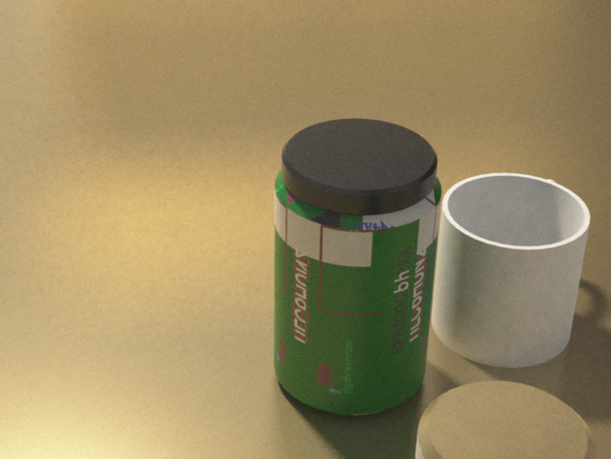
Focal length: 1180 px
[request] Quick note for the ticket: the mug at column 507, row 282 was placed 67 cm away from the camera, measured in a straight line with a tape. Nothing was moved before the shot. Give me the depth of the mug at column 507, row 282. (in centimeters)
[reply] The answer is 67 cm.
